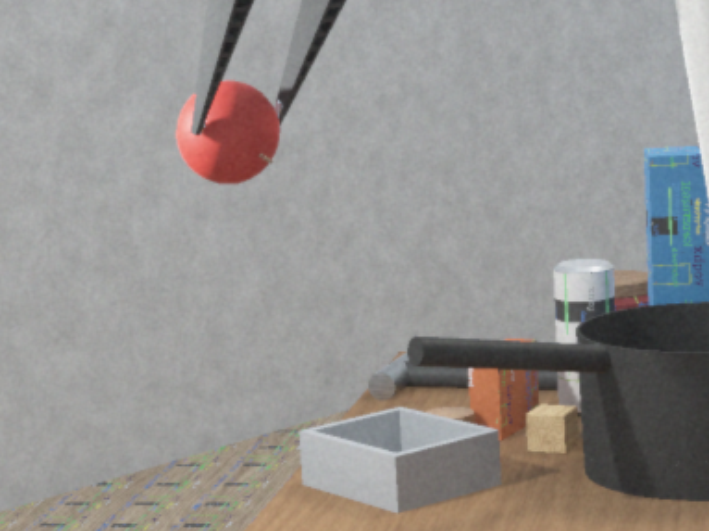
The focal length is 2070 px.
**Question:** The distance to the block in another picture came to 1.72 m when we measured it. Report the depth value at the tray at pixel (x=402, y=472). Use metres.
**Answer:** 1.56

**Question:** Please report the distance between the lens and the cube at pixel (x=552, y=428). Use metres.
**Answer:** 1.71

